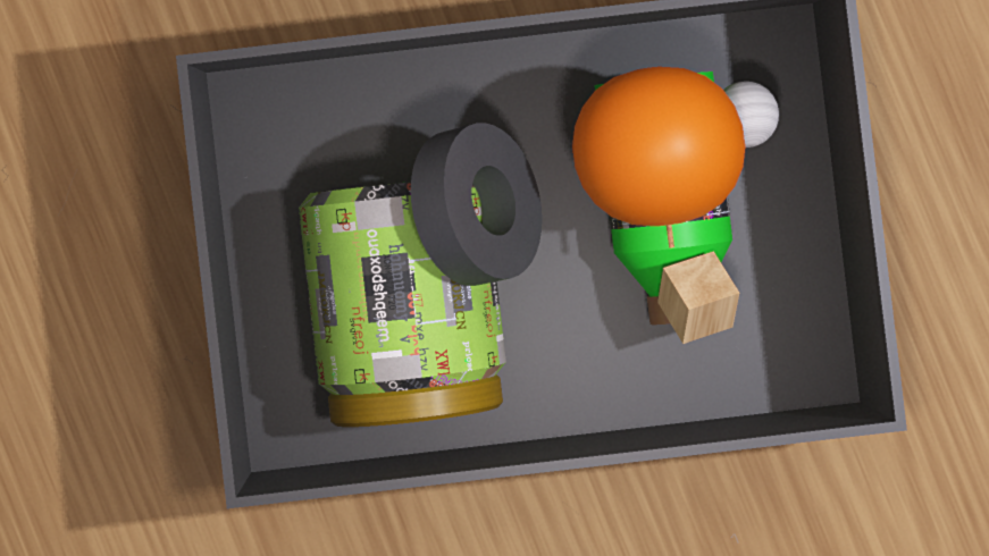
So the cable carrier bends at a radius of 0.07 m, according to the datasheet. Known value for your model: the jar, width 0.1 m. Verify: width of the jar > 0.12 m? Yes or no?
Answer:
no
